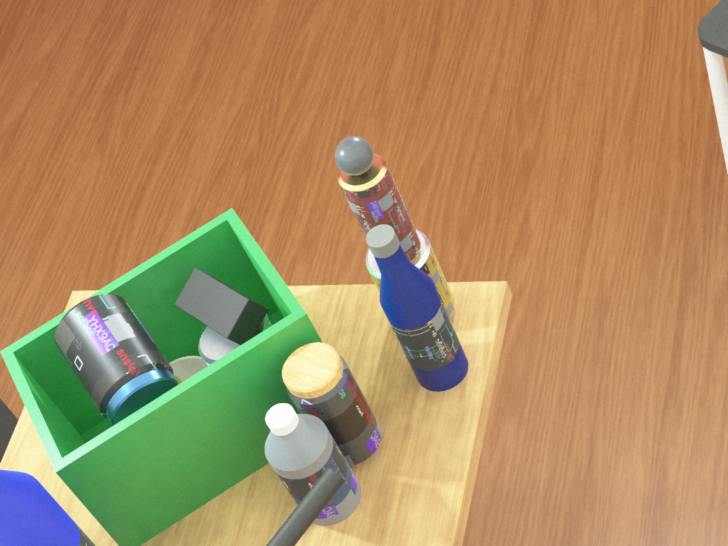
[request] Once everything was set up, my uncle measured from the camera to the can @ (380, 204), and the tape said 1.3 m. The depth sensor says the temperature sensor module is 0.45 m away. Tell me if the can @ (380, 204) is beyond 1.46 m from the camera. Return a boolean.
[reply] False
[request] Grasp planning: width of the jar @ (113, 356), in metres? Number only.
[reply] 0.07
